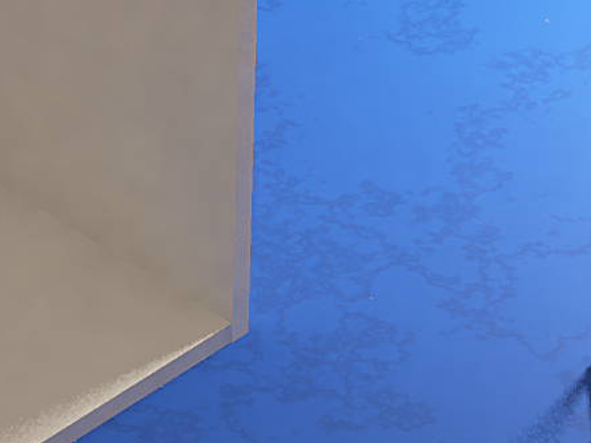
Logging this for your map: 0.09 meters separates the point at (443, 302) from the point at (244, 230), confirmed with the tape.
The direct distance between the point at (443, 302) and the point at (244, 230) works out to 0.09 meters.
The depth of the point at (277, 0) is 1.98 meters.
